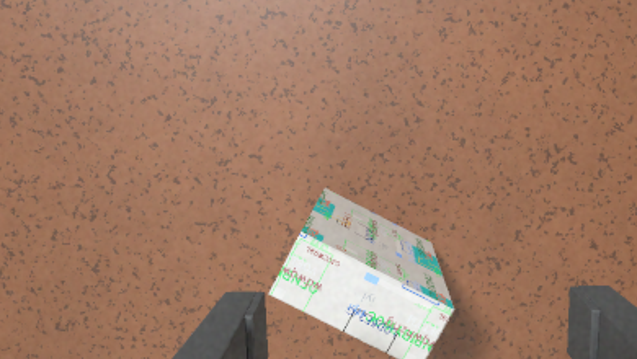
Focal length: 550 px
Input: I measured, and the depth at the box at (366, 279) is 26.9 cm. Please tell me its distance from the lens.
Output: 26.9 cm
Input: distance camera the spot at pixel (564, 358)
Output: 39 cm
